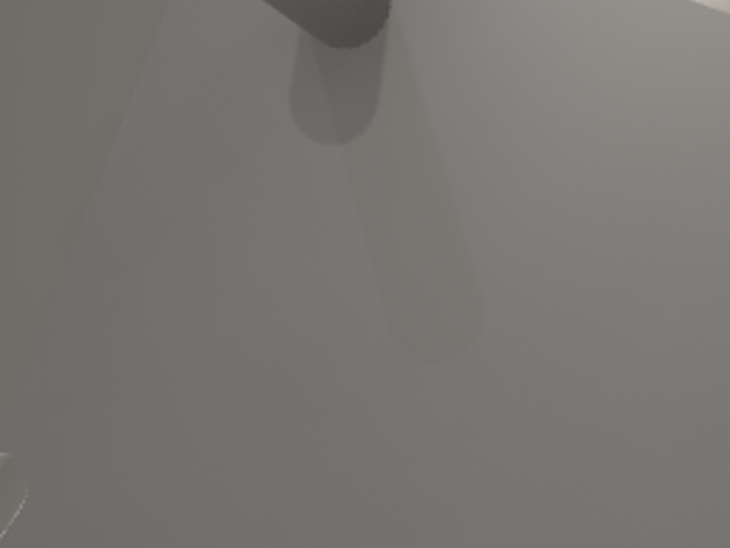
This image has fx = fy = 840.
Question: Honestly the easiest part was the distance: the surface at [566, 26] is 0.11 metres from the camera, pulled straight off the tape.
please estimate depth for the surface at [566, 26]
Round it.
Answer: 0.11 metres

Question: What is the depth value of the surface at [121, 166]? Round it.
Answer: Approximately 0.13 metres

